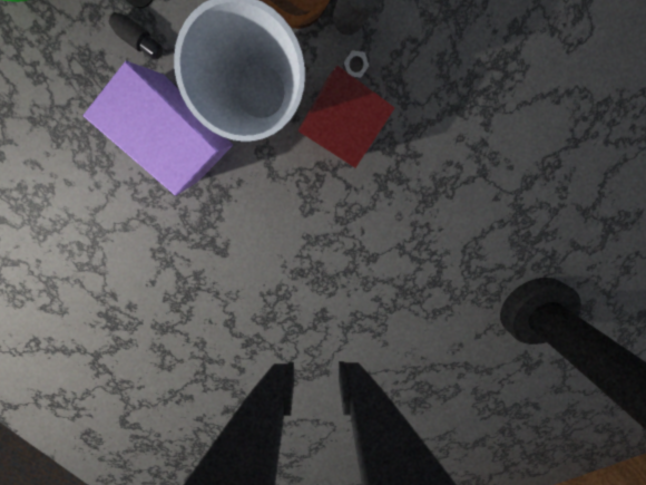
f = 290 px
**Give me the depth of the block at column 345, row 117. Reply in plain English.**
About 221 millimetres.

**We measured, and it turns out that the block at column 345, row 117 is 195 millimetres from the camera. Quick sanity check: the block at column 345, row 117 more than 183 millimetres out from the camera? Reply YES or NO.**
YES.

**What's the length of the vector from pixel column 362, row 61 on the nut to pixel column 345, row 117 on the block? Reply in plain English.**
Straight line: 61 millimetres.

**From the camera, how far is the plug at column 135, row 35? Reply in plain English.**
189 millimetres.

